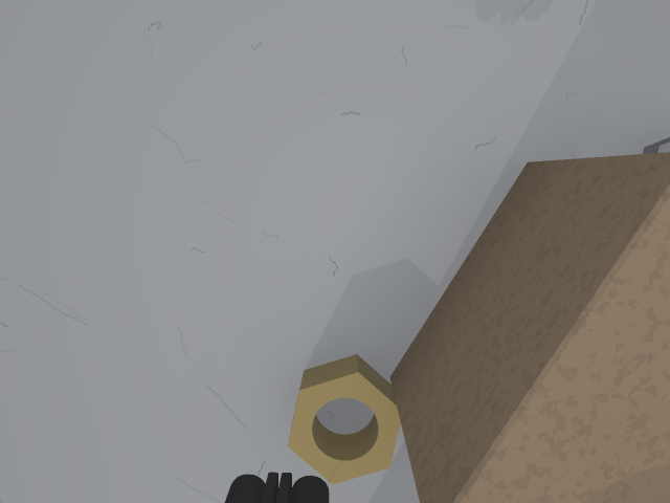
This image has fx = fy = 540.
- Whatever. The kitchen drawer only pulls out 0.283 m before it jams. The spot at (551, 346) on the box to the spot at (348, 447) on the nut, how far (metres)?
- 0.096 m.
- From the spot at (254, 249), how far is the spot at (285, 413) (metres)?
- 0.056 m.
